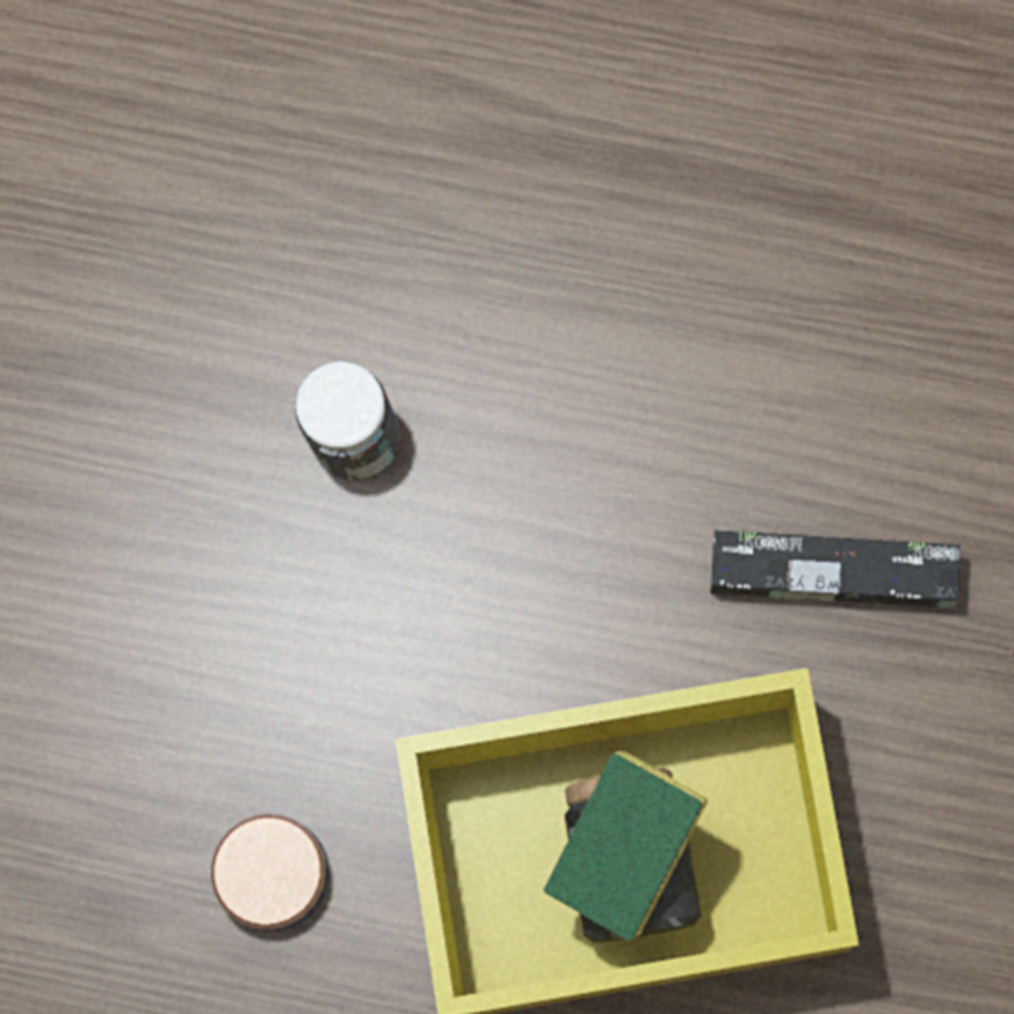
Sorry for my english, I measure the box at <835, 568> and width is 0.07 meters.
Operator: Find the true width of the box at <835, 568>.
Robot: It's 0.07 meters.
